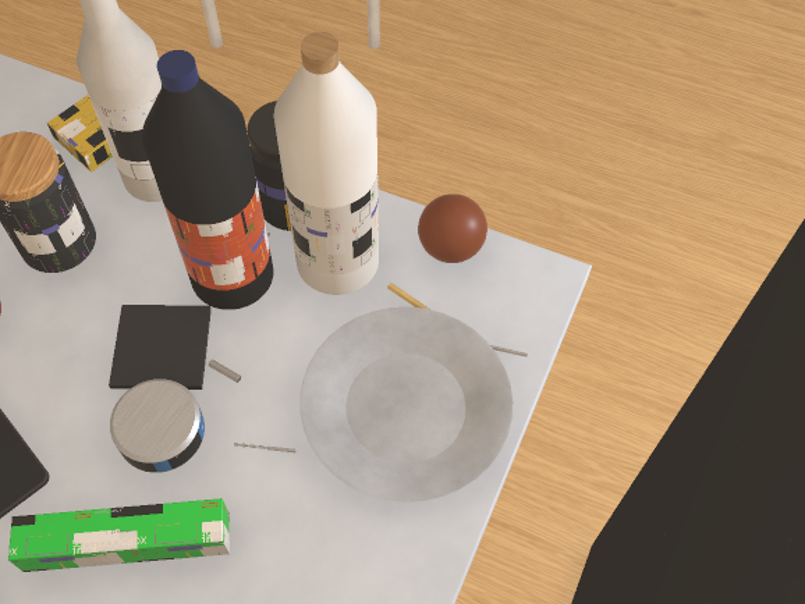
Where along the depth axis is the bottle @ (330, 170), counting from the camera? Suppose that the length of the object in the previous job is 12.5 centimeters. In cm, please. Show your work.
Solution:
Real size ≈ 8.4 cm
Edges: (282, 164), (377, 162)
Apparent size = √((377 - 282)² + (164 - 162)²) = 95 px
Focal length ≈ 970 px
Depth = focal length × real size / apparent size = 970 × 8.4 / 95 = 85.8 cm
